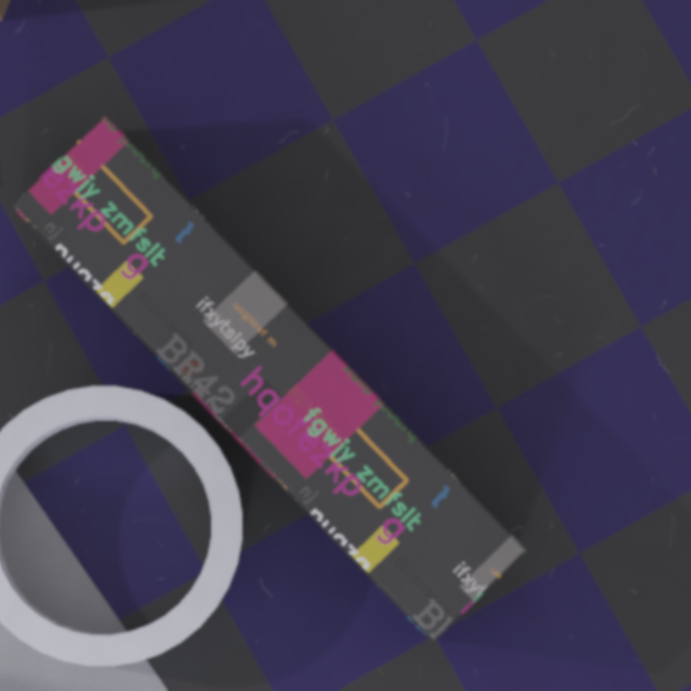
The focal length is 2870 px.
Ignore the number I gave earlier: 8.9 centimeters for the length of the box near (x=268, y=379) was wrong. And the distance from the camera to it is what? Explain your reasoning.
True size: about 20.8 cm
Endpoints: (57, 161), (478, 596)
Size in pixels = sqrt((478 - 57)^2 + (596 - 161)^2) = 605 px
Distance from the camera = focal length * true size / size in pixels = 2870 * 20.8 / 605 = 98.7 cm
